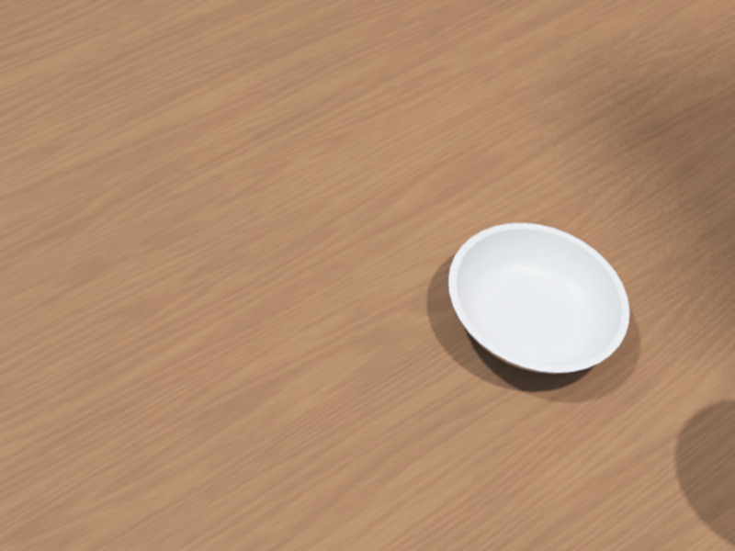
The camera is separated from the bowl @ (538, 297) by 642mm.
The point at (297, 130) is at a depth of 682mm.
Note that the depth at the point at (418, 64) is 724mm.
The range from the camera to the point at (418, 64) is 724mm.
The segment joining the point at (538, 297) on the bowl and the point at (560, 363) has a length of 37mm.
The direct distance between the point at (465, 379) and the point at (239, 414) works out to 96mm.
